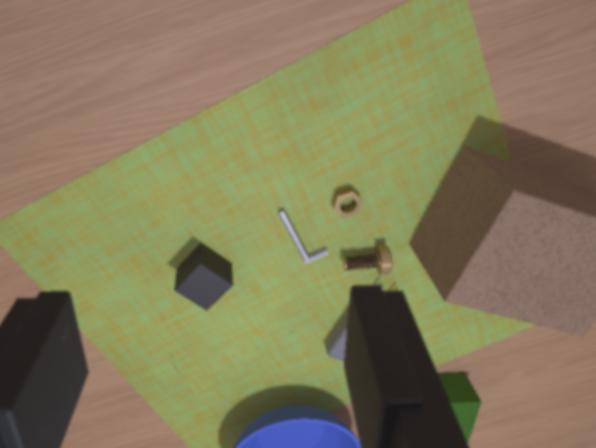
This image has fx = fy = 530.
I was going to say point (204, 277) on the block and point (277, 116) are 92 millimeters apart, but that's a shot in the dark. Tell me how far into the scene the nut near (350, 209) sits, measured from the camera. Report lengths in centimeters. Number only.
33.5

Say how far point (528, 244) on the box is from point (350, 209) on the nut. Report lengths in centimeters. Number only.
10.2

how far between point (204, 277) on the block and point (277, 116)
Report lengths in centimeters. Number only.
10.4

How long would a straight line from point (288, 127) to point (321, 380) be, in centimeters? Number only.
20.4

